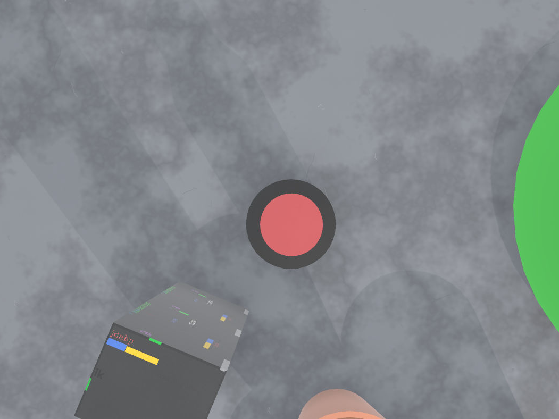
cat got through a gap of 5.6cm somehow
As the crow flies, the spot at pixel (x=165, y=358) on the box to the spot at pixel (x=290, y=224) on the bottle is 10.5cm.
